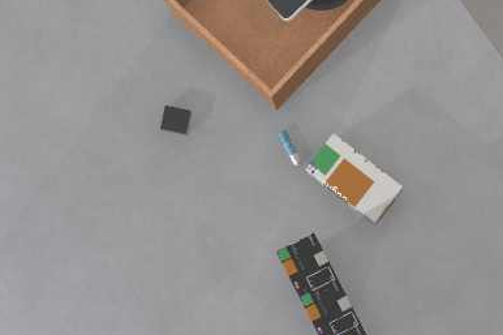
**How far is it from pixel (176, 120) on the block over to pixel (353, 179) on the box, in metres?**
about 0.26 metres

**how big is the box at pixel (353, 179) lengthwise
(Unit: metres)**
about 0.12 metres

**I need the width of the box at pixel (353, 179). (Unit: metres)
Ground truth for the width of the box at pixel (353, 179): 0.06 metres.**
0.06 metres

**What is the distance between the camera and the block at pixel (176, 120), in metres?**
about 3.38 metres

